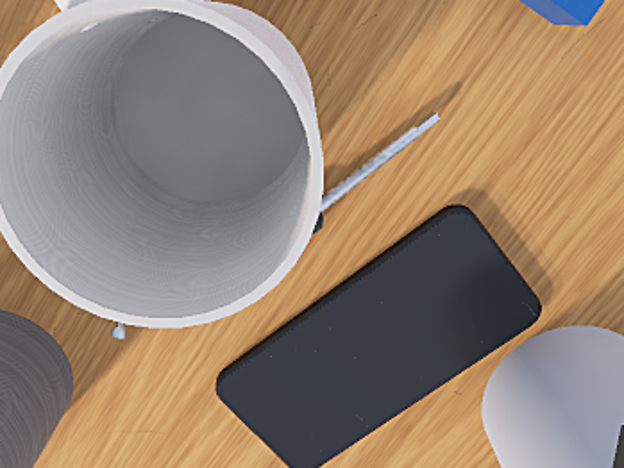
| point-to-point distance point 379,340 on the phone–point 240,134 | 11.5 cm. |
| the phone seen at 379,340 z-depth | 29.1 cm. |
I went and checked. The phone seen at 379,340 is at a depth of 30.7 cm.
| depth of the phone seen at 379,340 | 30.7 cm. |
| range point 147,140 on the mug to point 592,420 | 22.3 cm. |
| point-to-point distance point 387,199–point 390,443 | 13.9 cm. |
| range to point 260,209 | 25.4 cm. |
